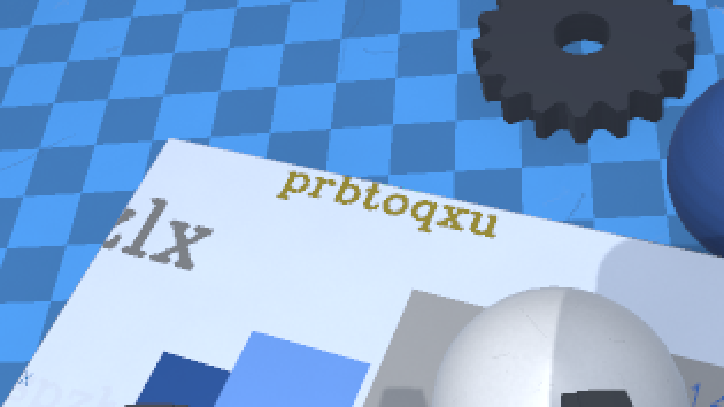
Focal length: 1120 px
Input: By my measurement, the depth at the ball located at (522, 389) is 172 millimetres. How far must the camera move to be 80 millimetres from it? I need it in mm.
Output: 92 millimetres
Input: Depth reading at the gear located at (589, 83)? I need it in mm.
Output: 275 millimetres
